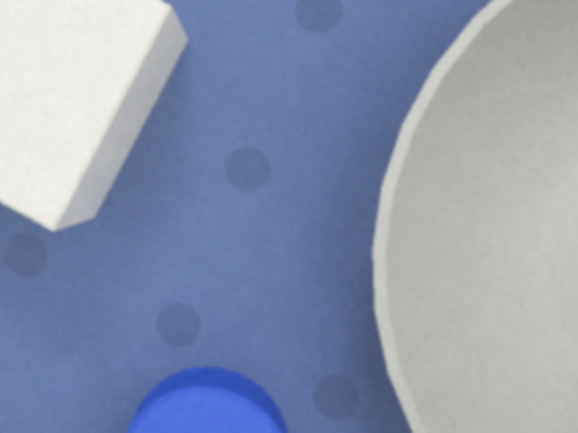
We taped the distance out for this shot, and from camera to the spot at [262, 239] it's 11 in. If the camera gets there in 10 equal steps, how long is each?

1.1 in

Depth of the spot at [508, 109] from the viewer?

10.4 in

